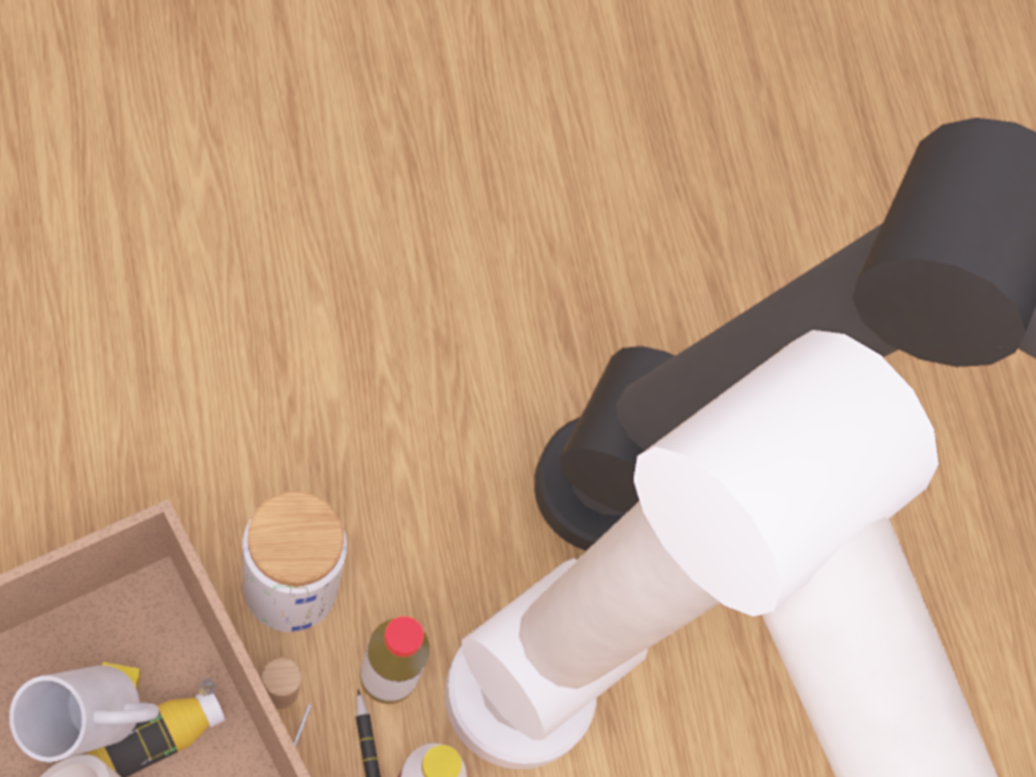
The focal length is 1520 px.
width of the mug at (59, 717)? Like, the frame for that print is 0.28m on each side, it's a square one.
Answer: 0.06m
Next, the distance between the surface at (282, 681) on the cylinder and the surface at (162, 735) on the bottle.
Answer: 0.11m
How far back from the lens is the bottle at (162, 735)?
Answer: 1.26m
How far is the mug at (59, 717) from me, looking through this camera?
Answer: 1.24m
